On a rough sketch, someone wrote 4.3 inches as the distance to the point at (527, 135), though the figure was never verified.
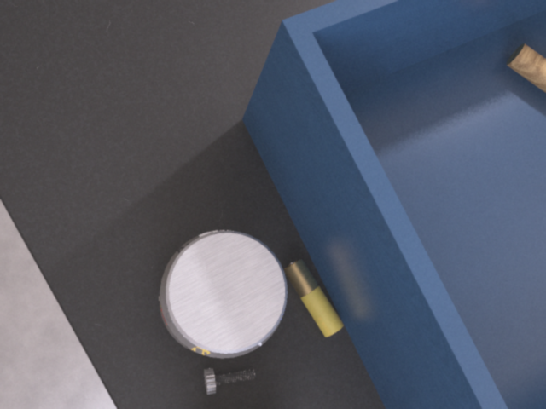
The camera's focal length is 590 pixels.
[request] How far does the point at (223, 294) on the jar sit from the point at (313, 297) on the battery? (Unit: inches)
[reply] 4.4
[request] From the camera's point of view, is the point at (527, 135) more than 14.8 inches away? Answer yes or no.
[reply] Yes
